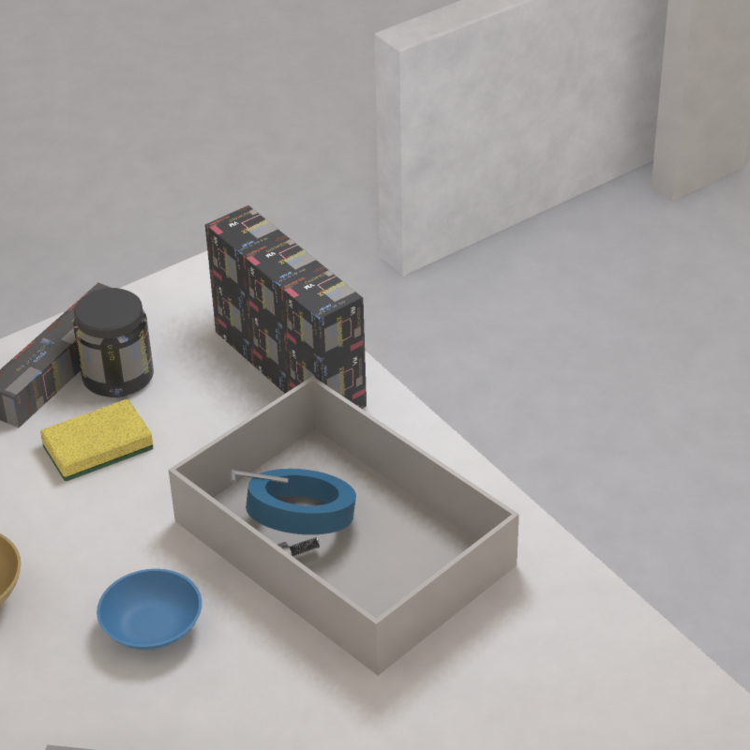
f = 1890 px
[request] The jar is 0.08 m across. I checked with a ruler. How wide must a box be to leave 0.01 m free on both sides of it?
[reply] 0.1 m
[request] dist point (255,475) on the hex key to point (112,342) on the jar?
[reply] 0.25 m
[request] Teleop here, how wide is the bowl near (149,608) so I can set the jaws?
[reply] 0.1 m
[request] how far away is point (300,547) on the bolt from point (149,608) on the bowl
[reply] 0.17 m
